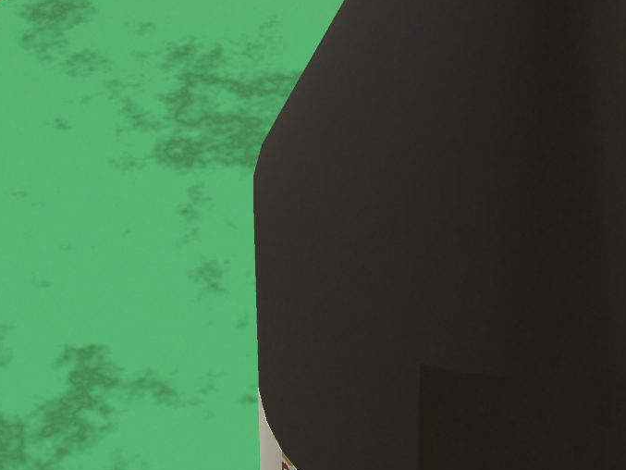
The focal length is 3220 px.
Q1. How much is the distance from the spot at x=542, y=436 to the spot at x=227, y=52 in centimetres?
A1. 35.1 cm

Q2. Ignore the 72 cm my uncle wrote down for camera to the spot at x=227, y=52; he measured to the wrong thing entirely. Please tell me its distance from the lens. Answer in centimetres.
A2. 77.1 cm

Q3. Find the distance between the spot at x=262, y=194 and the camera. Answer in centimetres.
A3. 44.7 cm

